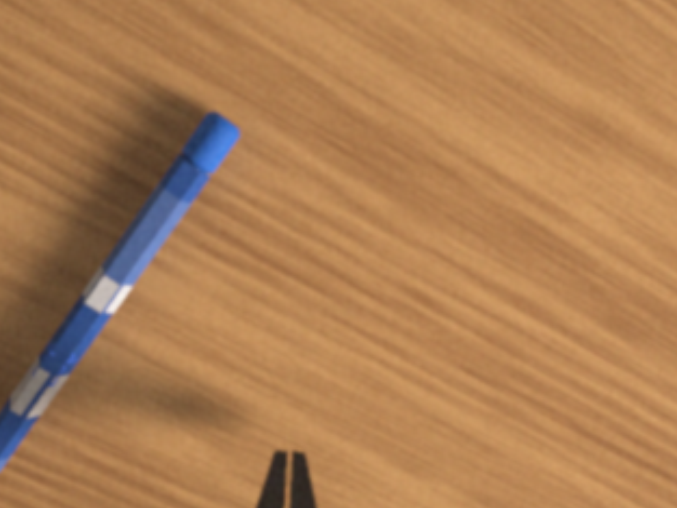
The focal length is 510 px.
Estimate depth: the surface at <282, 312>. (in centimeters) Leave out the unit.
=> 11.1
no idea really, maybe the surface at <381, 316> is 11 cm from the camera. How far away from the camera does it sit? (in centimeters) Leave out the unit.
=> 11.4
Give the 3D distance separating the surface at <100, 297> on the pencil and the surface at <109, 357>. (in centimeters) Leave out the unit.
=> 1.8
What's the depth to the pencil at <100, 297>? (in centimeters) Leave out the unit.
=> 9.8
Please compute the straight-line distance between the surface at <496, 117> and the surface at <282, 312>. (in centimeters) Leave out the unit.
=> 5.9
